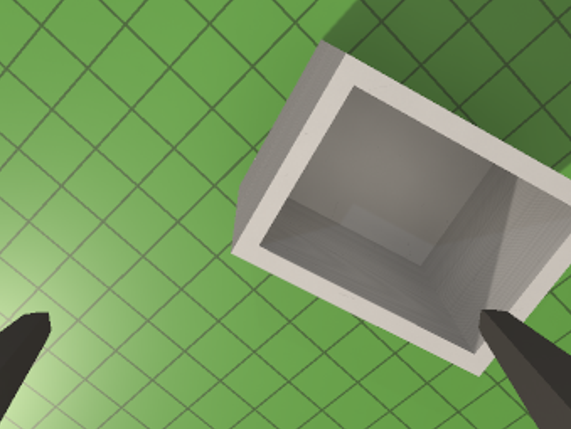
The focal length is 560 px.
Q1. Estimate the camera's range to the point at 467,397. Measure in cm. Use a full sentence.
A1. Seen from the camera, the point at 467,397 lies at a depth of 31.5 centimeters.

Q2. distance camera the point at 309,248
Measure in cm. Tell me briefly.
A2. The depth of the point at 309,248 is 22 centimeters.

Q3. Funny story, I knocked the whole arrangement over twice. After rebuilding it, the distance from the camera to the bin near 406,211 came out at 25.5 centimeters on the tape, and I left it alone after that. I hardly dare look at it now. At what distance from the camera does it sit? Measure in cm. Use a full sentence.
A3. The bin near 406,211 has a depth from the camera of 25.5 centimeters.

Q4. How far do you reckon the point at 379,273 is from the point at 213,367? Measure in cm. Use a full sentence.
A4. The segment joining the point at 379,273 and the point at 213,367 has a length of 11 centimeters.

